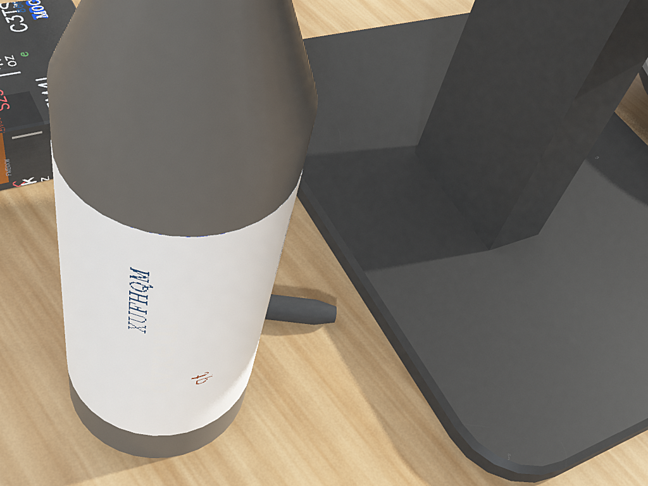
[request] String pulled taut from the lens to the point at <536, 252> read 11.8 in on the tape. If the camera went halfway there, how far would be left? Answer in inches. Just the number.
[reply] 5.9
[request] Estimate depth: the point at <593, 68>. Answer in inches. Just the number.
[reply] 9.2
